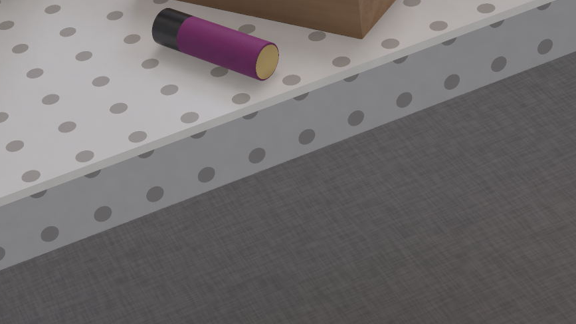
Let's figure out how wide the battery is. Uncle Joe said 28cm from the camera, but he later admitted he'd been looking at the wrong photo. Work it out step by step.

Depth: about 54.4 cm
Edges: (209, 61), (221, 25)
Size in pixels = sqrt((221 - 209)^2 + (61 - 25)^2) = 38 px
Focal length: about 1500 px
Actual size = depth * size in pixels / focal length = 54.4 * 38 / 1500 = 1.4 cm
